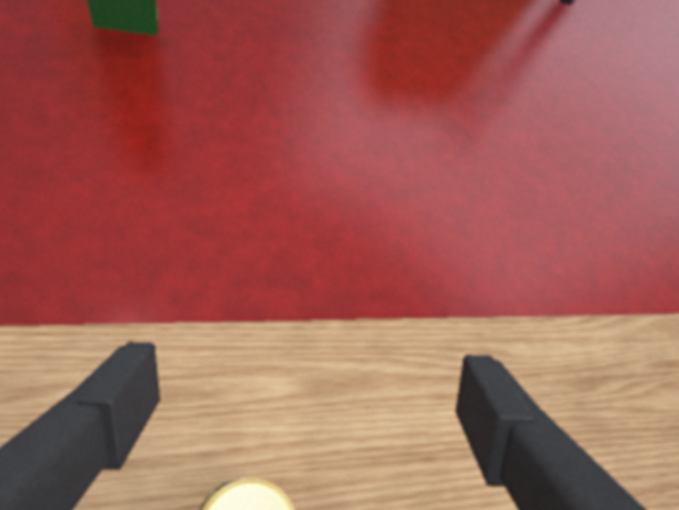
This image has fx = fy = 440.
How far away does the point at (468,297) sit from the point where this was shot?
149.8 cm
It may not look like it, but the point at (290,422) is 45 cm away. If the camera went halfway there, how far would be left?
22.5 cm
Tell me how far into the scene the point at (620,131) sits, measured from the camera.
220 cm
